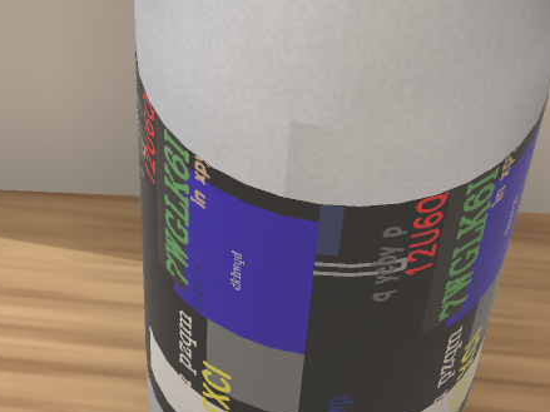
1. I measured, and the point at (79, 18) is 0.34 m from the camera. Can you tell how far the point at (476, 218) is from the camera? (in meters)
0.261
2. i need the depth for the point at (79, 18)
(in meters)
0.34
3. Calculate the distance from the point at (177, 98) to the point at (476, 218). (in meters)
0.054
